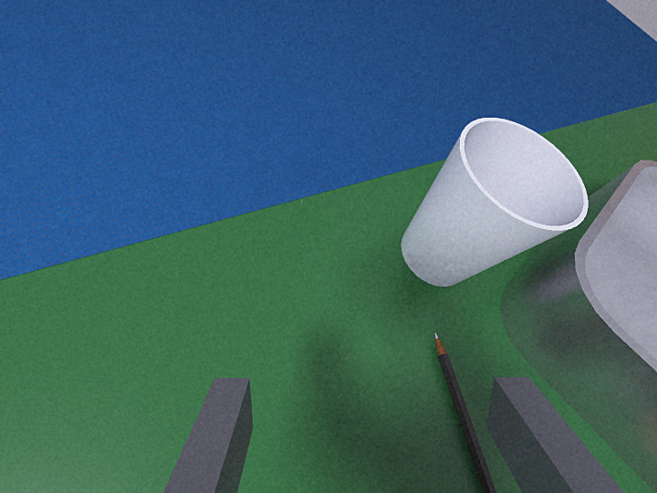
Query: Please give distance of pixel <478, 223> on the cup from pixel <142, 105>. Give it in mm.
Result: 1476
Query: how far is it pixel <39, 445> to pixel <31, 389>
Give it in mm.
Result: 29
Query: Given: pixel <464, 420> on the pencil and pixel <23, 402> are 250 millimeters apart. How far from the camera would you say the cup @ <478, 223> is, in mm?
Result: 210
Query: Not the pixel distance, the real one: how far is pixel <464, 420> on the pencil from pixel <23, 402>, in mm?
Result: 250
